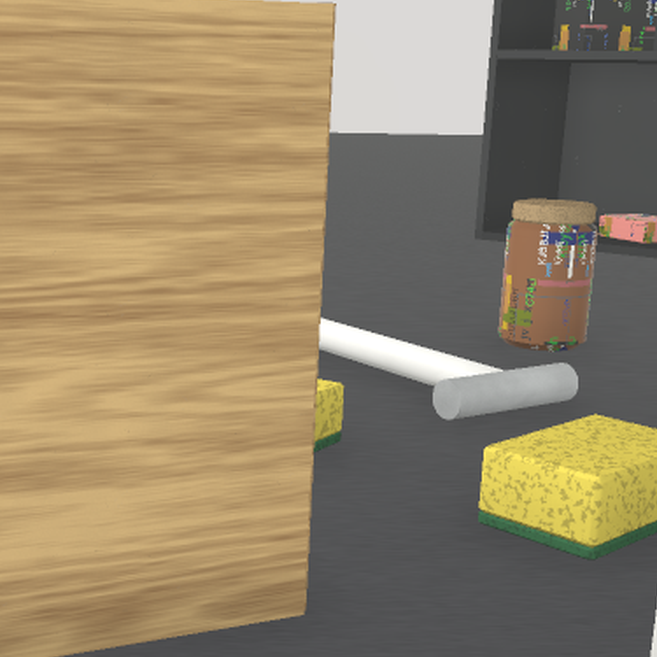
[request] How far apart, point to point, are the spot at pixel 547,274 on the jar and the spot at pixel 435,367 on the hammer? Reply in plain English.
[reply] My estimate is 19cm.
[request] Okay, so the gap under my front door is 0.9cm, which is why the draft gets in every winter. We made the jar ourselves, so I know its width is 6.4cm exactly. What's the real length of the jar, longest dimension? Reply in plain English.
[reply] 11.3cm.
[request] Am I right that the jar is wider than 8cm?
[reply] nope
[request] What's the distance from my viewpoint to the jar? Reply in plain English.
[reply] 93.4cm.
